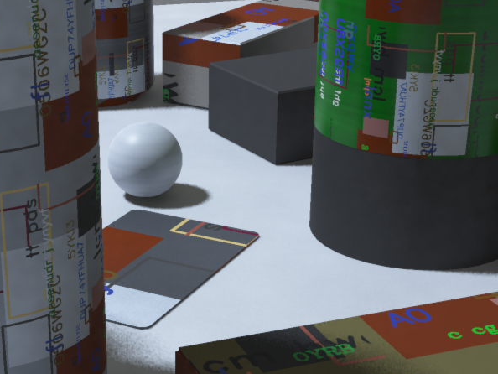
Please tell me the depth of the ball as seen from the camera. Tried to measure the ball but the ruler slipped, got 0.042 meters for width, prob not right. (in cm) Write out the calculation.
Actual size ≈ 2.9 cm
Opposite edges: (107, 159), (181, 159)
Size in the image = 181 − 107 = 74 px
Focal length ≈ 1150 px
Distance = focal length × actual size ÷ size in the image = 1150 × 2.9 ÷ 74 = 45.1 cm
